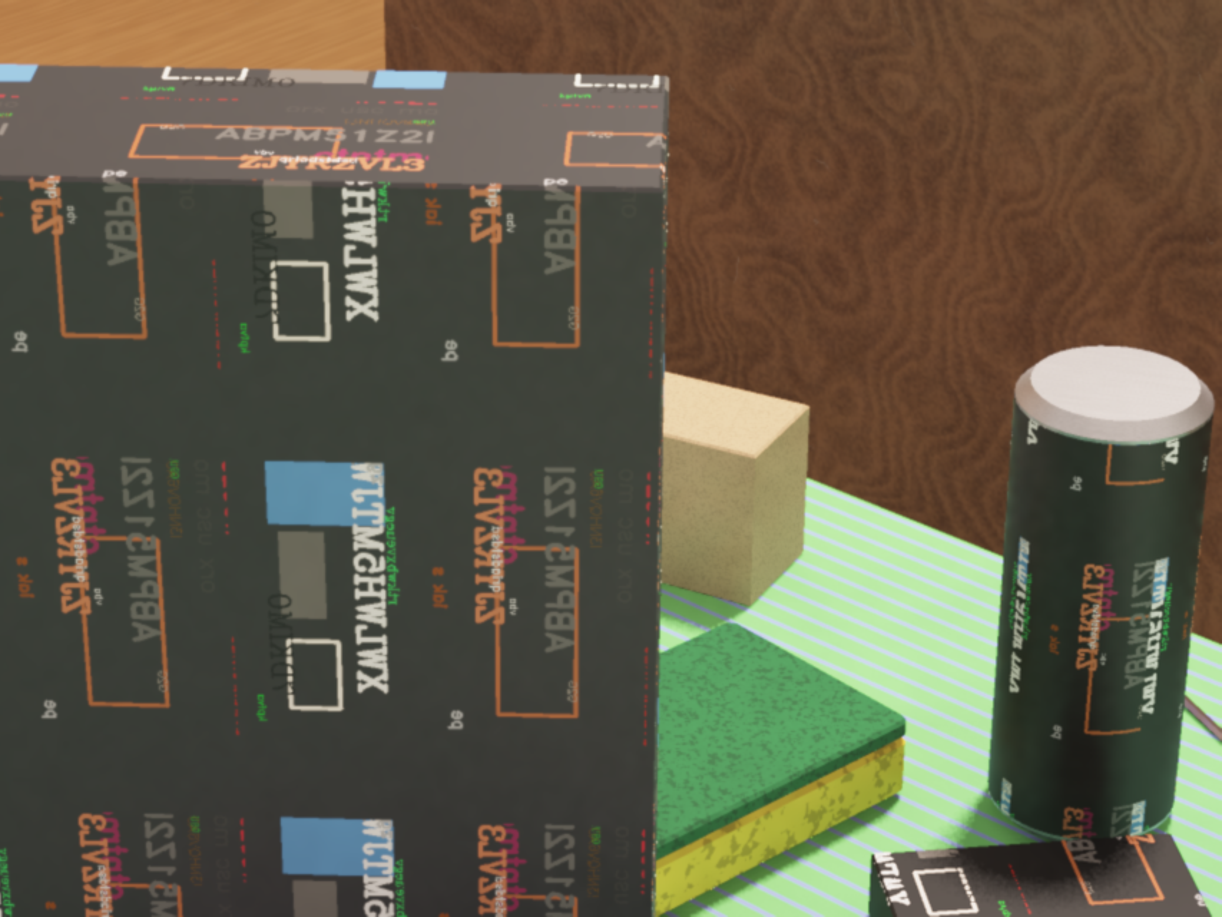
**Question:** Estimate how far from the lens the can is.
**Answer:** 92 centimetres.

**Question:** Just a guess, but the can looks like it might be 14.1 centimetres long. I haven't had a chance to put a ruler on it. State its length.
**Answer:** 13.8 centimetres.

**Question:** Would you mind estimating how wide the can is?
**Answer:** 5.2 centimetres.

